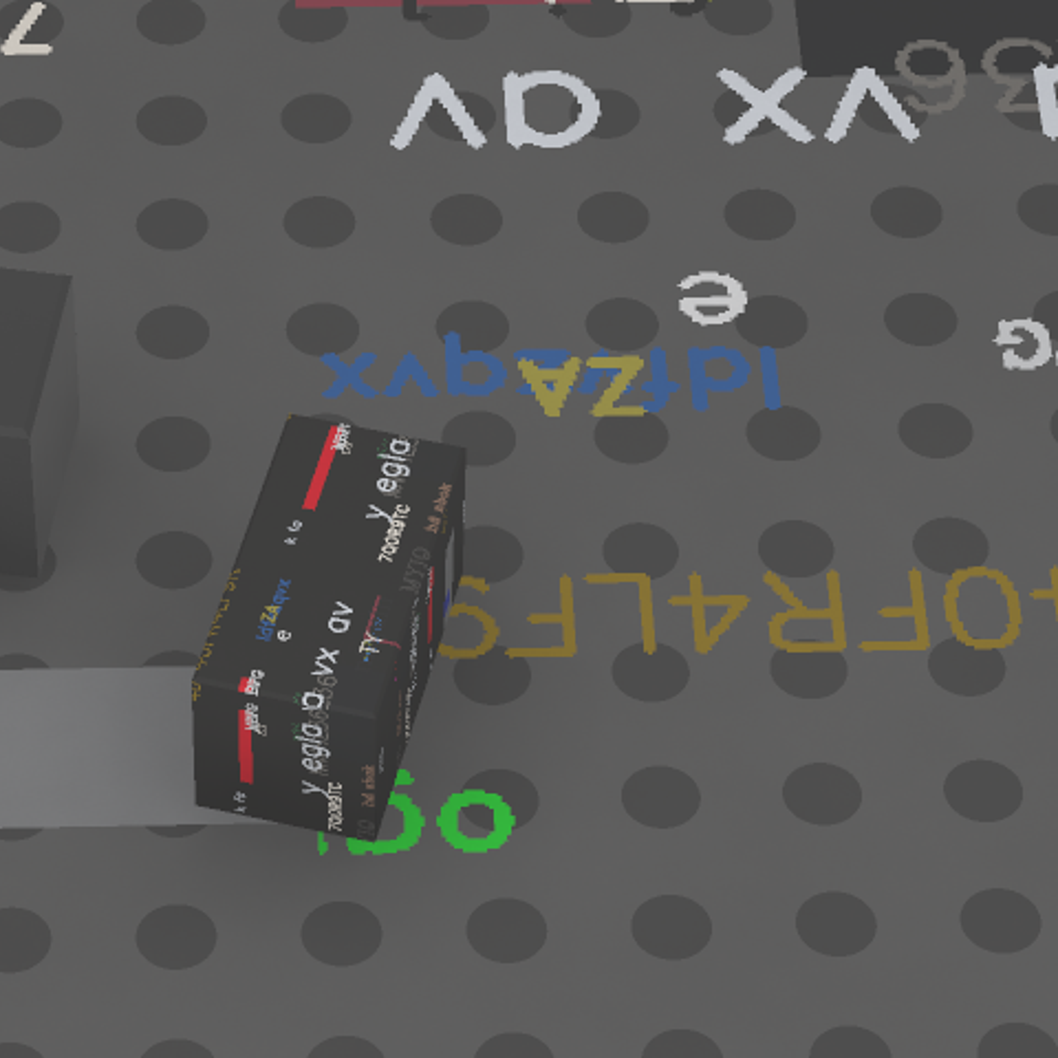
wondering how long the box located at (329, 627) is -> 78 mm
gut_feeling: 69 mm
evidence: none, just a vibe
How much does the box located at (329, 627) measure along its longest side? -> 78 mm
